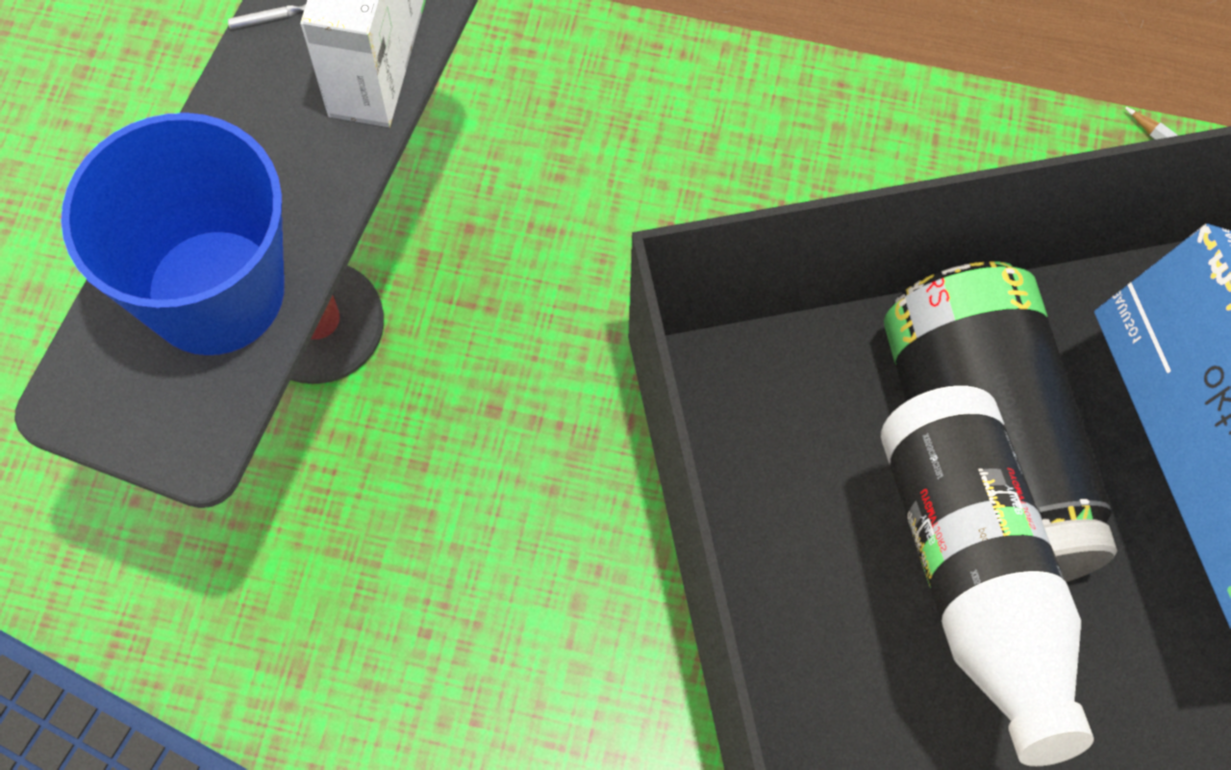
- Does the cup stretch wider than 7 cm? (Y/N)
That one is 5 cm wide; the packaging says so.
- N
